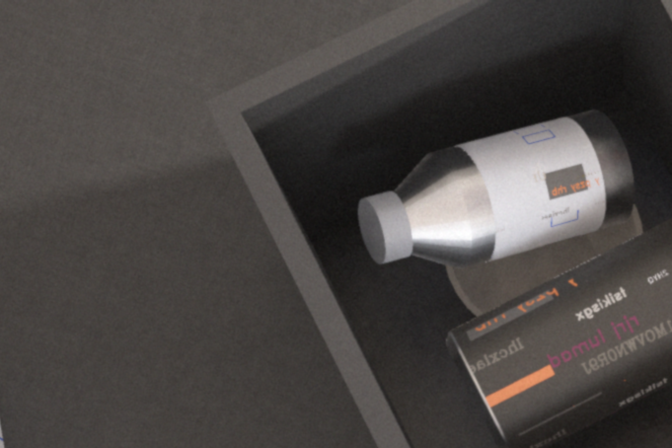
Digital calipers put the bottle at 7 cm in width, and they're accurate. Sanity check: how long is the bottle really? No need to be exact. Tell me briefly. 16 cm end to end.
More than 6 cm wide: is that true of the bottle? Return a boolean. true
